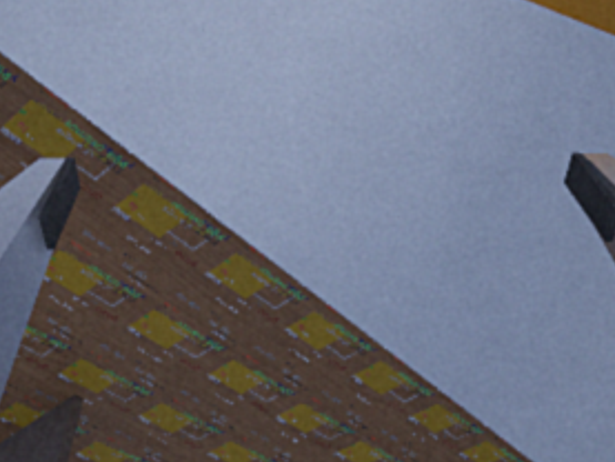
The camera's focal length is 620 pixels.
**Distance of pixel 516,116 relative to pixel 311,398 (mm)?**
1919

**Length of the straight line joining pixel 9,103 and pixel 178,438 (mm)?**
1459

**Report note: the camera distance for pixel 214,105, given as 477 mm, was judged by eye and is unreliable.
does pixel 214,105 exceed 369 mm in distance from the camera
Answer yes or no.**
Yes

